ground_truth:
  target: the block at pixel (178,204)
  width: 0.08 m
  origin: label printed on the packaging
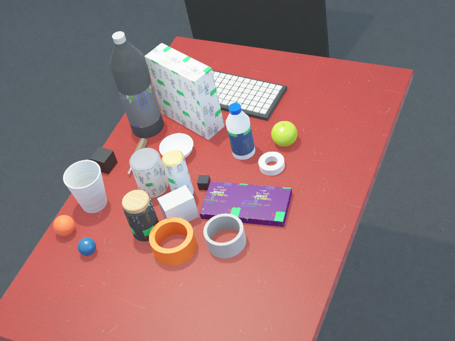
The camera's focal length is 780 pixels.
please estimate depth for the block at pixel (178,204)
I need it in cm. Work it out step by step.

Actual size = 8.0 cm (as stated)
Opposite edges: (163, 214), (194, 200)
Size in the image = √((194 − 163)² + (214 − 200)²) = 34 px
Distance = focal length × actual size ÷ size in the image = 780 × 8.0 ÷ 34 = 183.5 cm
